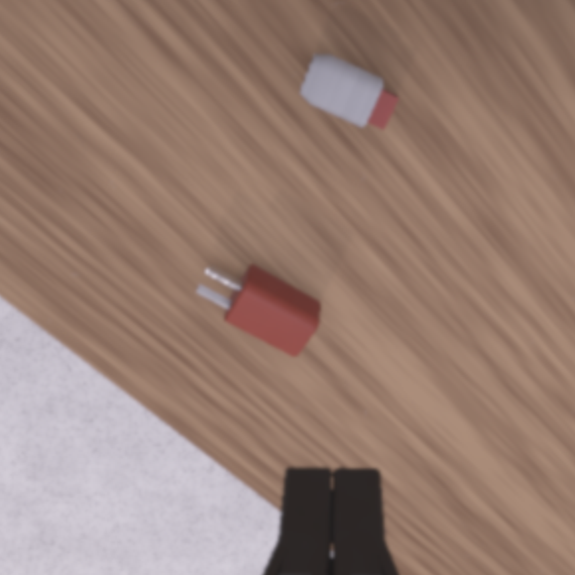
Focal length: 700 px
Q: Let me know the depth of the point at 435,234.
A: 35.8 cm
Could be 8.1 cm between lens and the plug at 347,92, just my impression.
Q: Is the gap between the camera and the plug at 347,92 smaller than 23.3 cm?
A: no
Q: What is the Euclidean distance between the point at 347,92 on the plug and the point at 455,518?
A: 28.3 cm
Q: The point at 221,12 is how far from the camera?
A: 31.9 cm
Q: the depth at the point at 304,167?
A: 34.7 cm
